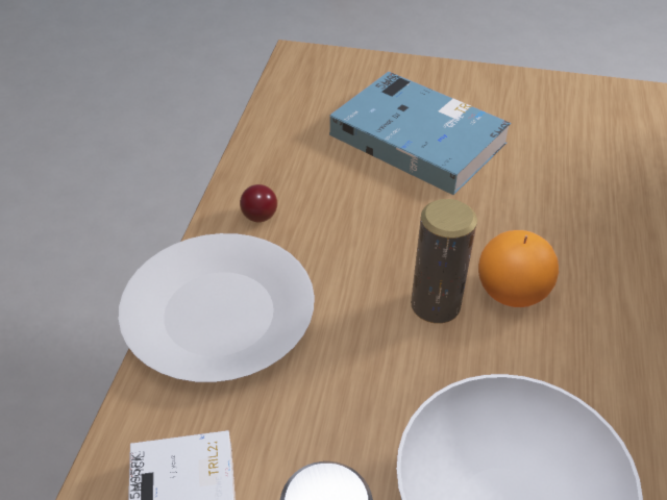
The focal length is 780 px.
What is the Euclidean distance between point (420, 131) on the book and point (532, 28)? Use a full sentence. The segment joining point (420, 131) on the book and point (532, 28) has a length of 63.5 in.
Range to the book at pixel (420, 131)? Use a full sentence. The camera sees the book at pixel (420, 131) at a depth of 38.9 in.
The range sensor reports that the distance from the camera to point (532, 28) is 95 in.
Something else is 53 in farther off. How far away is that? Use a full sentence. That comes to 148 in.
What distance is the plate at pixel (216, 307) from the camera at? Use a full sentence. Seen from the camera, the plate at pixel (216, 307) lies at a depth of 32.2 in.
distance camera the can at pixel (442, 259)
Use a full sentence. The range from the camera to the can at pixel (442, 259) is 29 in.
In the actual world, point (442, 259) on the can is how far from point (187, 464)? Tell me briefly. Straight-line distance, point (442, 259) on the can to point (187, 464): 11.7 in.
